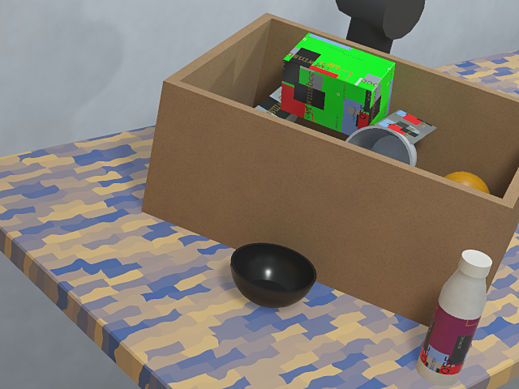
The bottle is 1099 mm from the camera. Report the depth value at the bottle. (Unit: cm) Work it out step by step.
Distance from the camera ~ 109.9 cm, as given
No estimate is needed, so the answer is 109.9 cm.
